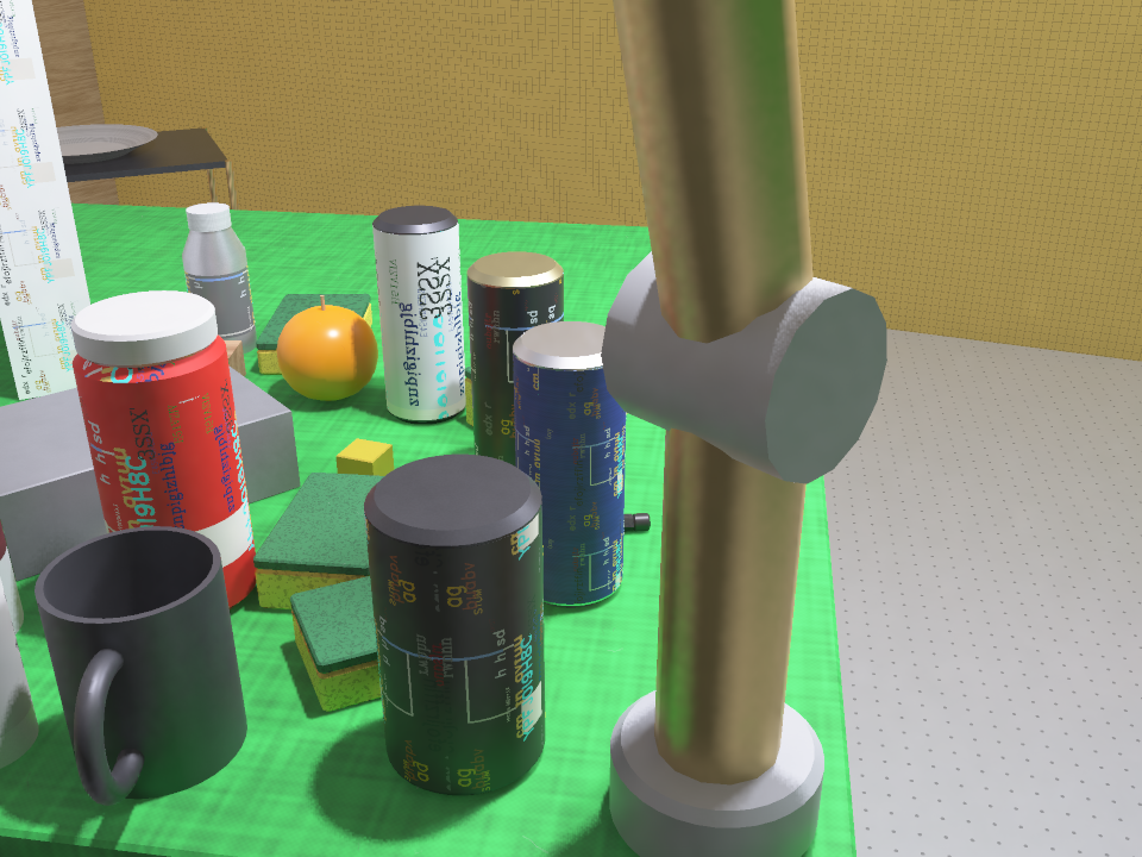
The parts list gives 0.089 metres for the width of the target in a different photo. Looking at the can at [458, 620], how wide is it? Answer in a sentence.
In reality, the can at [458, 620] is 0.063 metres wide.
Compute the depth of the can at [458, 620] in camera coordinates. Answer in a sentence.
The z-distance from the camera to the can at [458, 620] is 0.417 metres.
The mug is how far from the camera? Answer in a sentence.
Seen from the camera, the mug lies at a depth of 0.431 metres.
